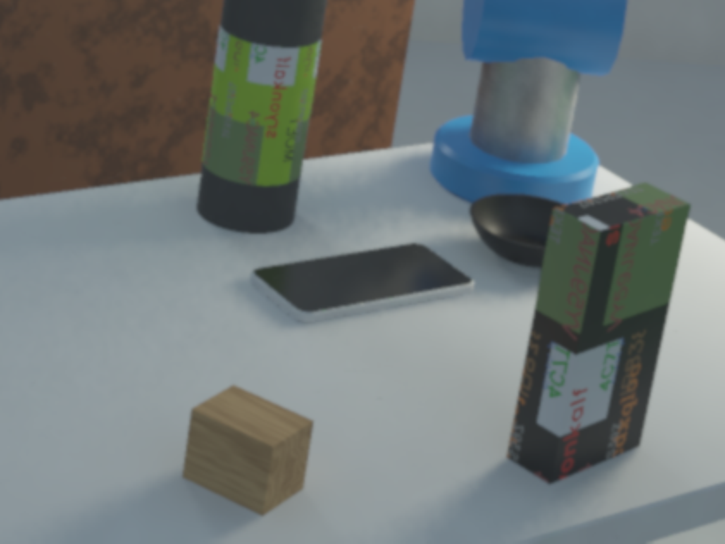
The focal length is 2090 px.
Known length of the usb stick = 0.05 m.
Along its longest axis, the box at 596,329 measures 0.18 m.
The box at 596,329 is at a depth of 1.27 m.
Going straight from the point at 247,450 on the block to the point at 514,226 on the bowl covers 0.48 m.
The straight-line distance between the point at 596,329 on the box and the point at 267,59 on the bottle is 0.38 m.
